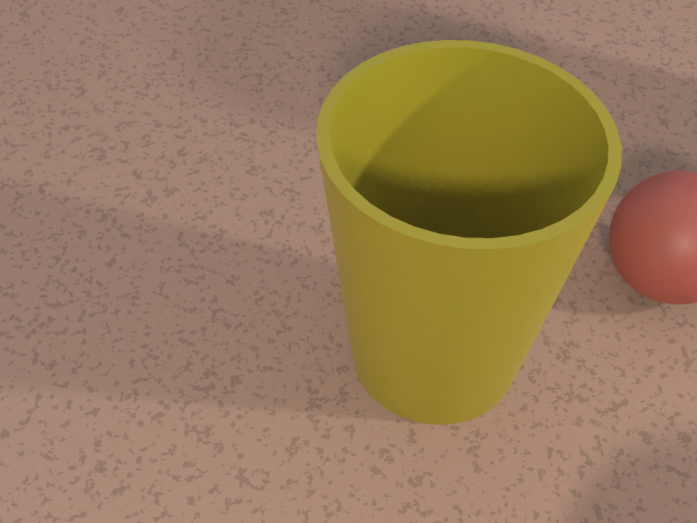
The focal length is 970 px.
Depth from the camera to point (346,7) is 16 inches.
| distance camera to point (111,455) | 10.6 inches |
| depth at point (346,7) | 16 inches |
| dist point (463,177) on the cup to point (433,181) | 0.3 inches |
